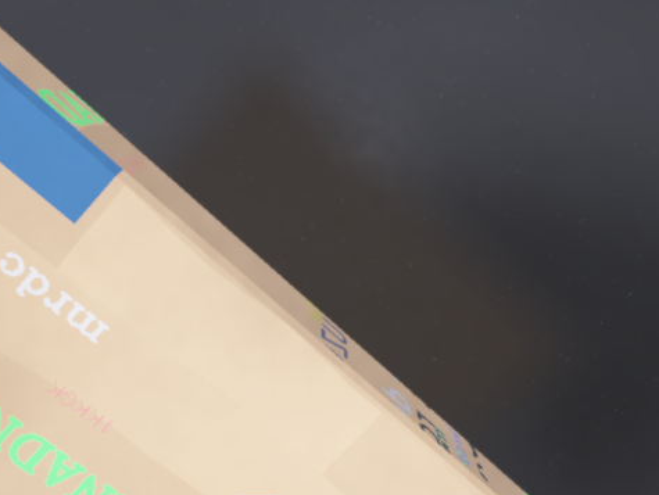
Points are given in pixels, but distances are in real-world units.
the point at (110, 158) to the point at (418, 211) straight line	81 cm
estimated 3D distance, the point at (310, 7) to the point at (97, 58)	31 cm
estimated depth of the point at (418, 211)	95 cm
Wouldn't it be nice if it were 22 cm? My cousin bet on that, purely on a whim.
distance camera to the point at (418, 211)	95 cm
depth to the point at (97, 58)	90 cm
